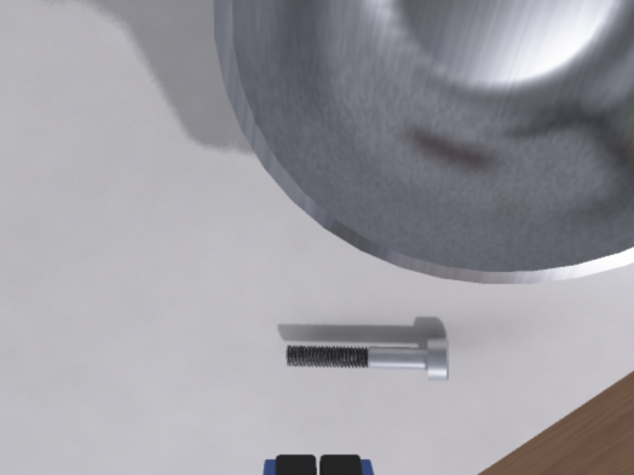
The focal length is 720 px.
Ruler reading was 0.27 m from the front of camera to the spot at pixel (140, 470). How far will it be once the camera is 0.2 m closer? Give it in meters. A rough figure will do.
0.07 m
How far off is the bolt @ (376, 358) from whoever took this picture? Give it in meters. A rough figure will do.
roughly 0.21 m
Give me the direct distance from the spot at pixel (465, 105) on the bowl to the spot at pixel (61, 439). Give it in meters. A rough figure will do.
roughly 0.19 m
